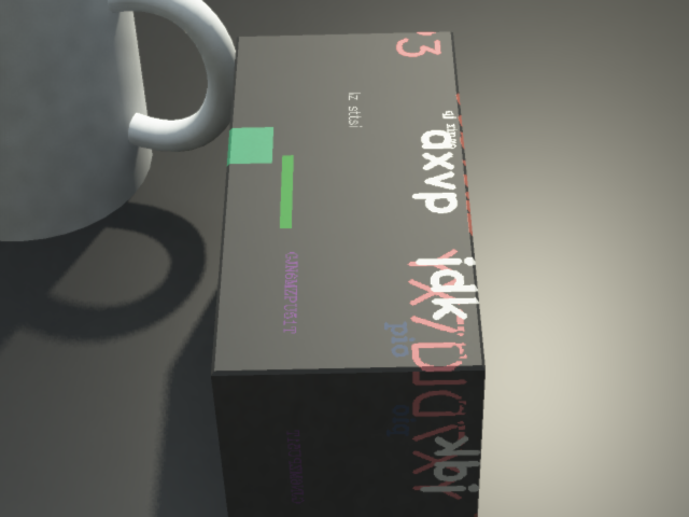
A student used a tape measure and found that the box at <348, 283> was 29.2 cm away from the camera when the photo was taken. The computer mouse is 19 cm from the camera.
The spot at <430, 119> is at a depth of 32.7 cm.
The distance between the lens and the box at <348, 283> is 29.2 cm.
